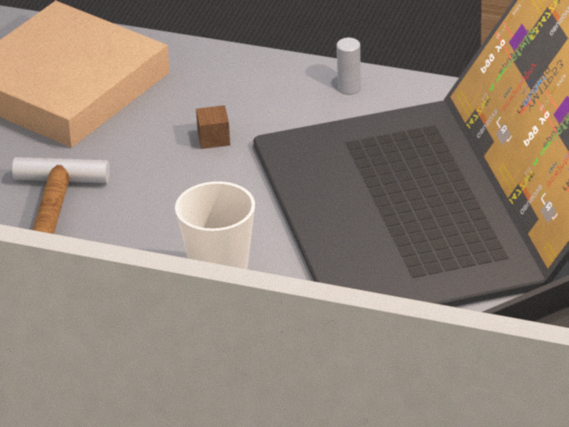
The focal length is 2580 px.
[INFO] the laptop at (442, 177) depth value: 9.8 feet
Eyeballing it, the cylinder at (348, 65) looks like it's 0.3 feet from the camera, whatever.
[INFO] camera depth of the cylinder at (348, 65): 10.2 feet
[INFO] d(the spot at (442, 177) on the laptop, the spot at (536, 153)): 0.4 feet
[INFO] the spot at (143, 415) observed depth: 7.3 feet
